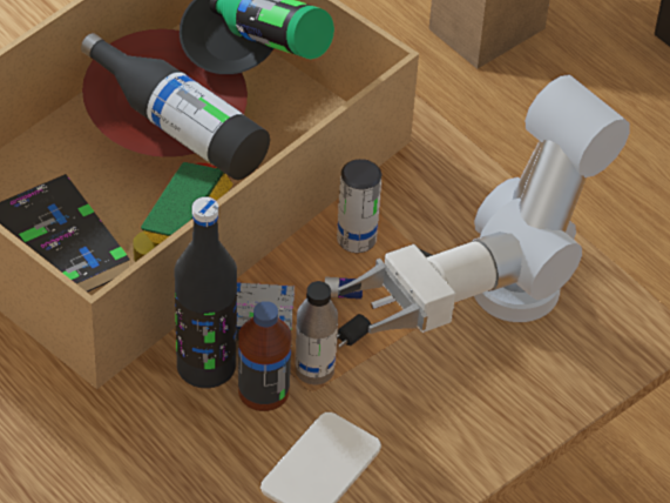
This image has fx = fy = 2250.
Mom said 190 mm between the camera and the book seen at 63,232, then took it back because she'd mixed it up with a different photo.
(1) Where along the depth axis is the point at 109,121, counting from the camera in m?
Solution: 3.02 metres.
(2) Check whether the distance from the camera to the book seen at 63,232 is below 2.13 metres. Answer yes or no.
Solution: No.
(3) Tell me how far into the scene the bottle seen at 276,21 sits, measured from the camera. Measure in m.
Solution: 2.96 metres.
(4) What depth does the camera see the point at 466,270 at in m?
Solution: 2.73 metres.
